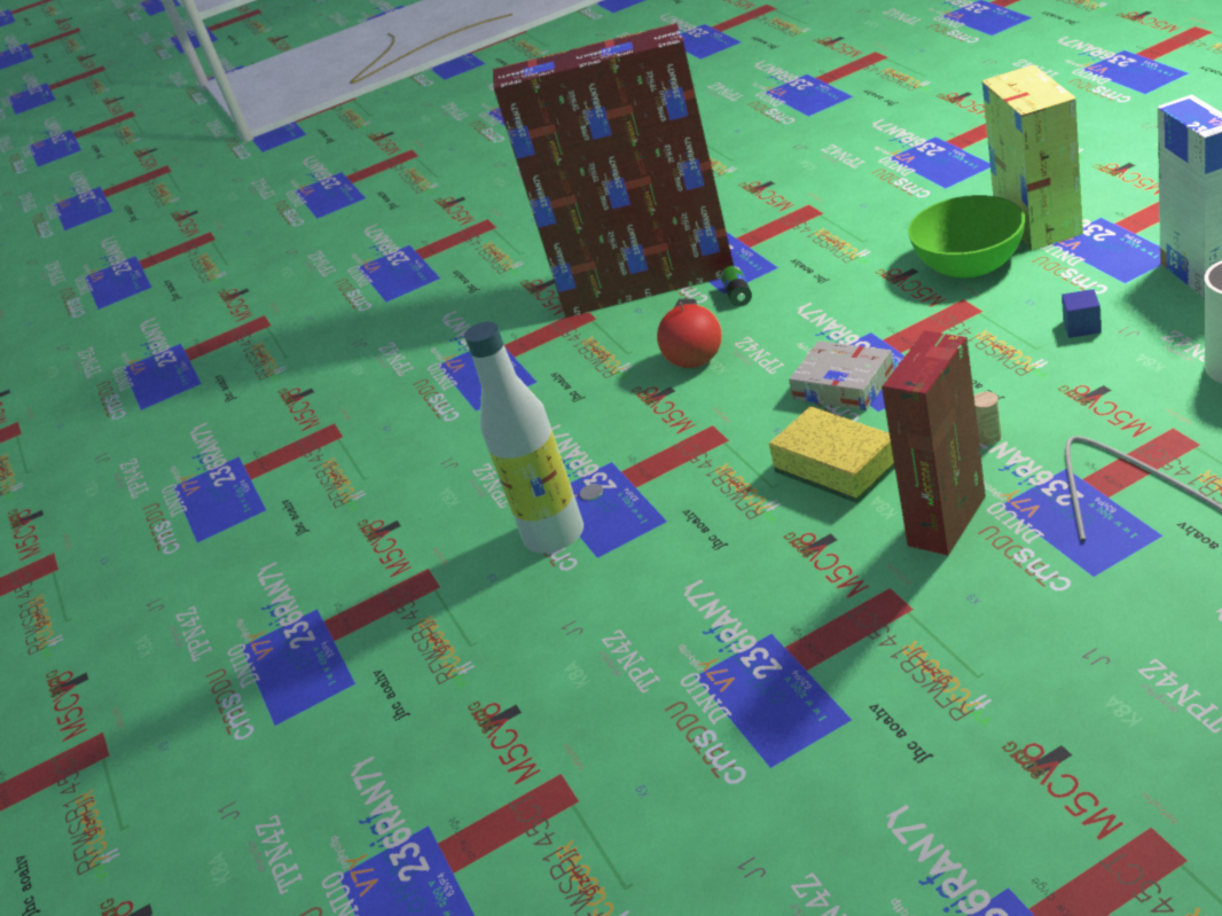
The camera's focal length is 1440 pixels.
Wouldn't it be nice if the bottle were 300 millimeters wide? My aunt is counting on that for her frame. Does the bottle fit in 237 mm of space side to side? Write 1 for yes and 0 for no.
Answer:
1
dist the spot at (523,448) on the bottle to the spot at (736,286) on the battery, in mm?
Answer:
It comes to 430 mm.
